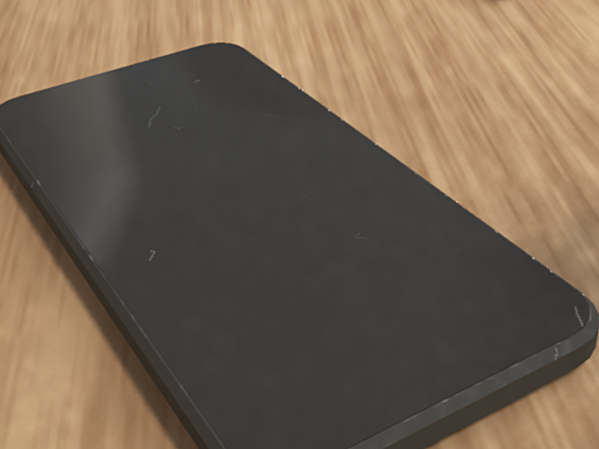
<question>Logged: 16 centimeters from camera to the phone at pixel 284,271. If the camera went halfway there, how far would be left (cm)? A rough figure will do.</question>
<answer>That would be 8 centimeters.</answer>
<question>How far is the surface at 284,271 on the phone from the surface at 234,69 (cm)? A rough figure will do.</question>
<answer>It comes to 8 centimeters.</answer>
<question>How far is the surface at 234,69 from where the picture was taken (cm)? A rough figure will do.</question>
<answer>Depth: 23 centimeters.</answer>
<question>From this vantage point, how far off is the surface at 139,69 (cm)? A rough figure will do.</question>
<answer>The camera is 23 centimeters from the surface at 139,69.</answer>
